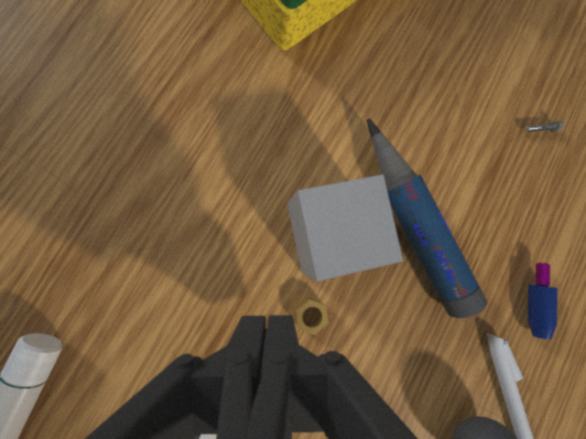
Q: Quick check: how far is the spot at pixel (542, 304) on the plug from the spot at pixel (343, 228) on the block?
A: Approx. 108 mm.
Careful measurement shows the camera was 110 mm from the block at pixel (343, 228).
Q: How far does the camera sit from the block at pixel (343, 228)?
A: 110 mm.
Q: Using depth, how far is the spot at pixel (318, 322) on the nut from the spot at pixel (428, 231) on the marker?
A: Approx. 60 mm.
